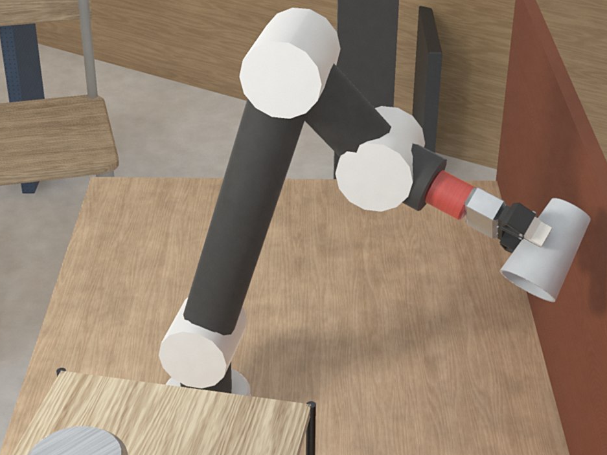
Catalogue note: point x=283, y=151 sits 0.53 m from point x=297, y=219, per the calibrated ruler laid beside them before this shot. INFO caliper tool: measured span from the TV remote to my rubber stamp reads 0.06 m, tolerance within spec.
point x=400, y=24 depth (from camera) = 2.87 m.
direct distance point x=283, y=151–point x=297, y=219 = 0.53 m.
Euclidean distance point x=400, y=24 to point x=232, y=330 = 1.86 m.
